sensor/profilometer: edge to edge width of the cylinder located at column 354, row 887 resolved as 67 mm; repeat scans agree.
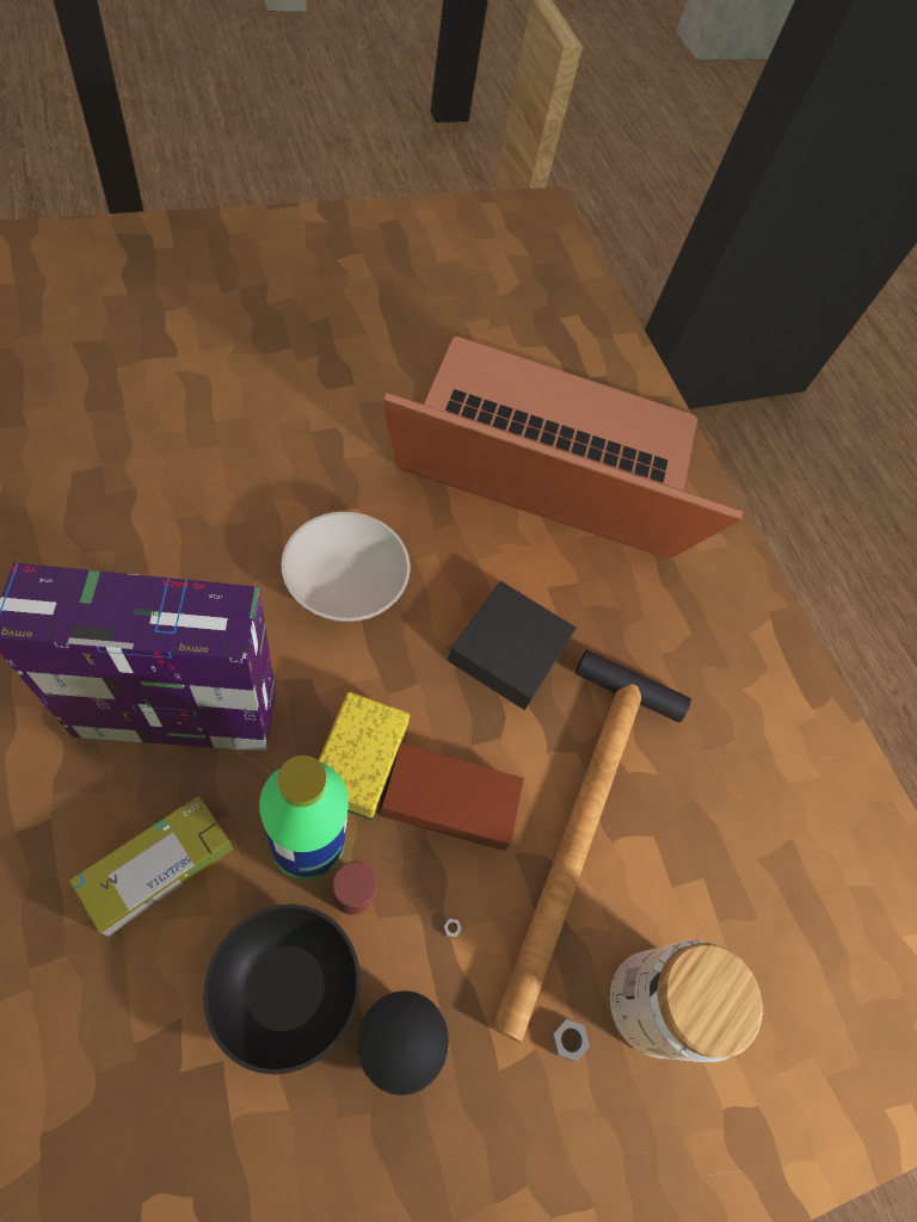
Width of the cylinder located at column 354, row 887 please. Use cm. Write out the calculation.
Physical size ≈ 6.7 cm (given)
No estimate is needed, so the answer is 6.7 cm.
